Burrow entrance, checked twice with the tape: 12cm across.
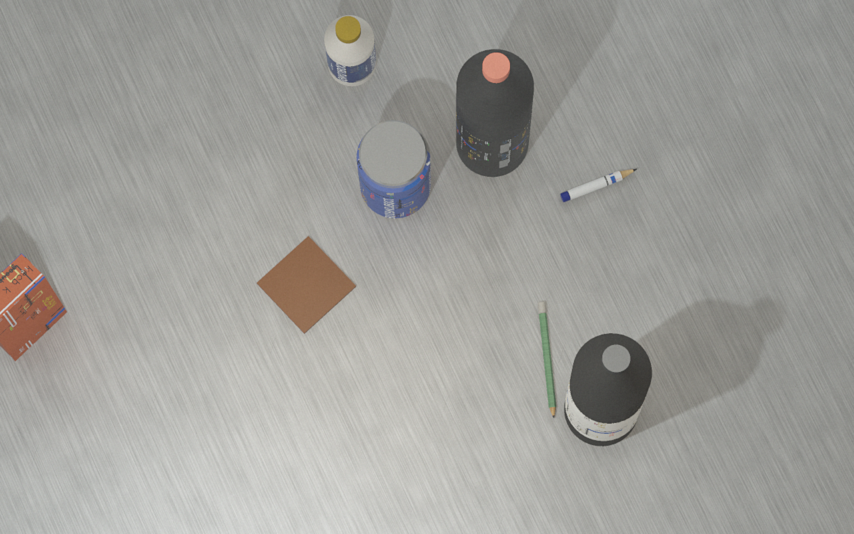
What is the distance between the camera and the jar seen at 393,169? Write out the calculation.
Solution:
True span ≈ 8.3 cm
Edge pixels: (357, 170), (429, 167)
Apparent span = √((429 - 357)² + (170 - 167)²) = 72 px
Focal length ≈ 2800 px
Distance from the camera = focal length · true span / apparent span = 2800 · 8.3 / 72 = 322.8 cm
